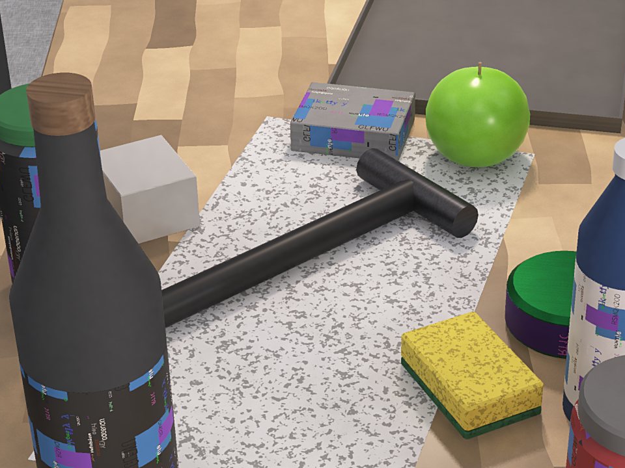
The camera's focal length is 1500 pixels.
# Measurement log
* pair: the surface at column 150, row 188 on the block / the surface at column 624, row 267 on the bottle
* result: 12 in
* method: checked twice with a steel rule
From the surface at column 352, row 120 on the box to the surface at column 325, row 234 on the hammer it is 5 in.
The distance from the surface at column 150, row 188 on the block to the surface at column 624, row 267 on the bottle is 12 in.
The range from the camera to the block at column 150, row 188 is 34 in.
